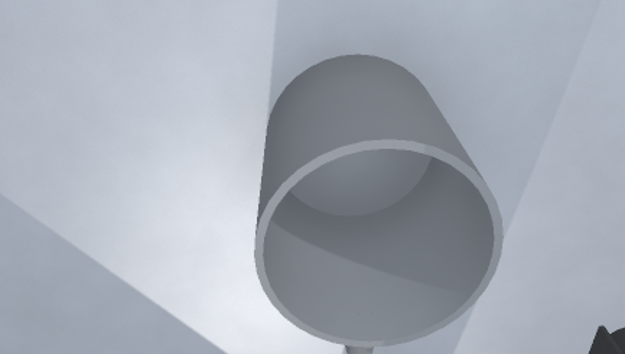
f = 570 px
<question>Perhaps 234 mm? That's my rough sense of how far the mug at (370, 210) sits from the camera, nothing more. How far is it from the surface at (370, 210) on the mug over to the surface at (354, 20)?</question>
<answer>Approx. 92 mm.</answer>
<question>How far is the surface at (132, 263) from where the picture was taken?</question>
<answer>Approx. 306 mm.</answer>
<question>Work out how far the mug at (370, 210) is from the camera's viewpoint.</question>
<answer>Approx. 291 mm.</answer>
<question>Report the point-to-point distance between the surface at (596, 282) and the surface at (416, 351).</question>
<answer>Approx. 110 mm.</answer>
